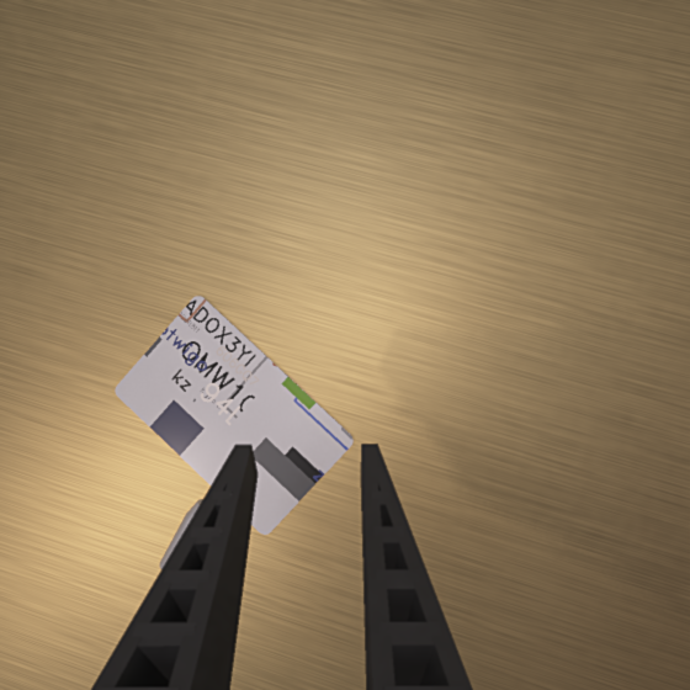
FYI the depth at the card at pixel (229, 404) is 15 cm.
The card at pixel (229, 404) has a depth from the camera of 15 cm.
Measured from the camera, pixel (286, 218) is 15 cm away.
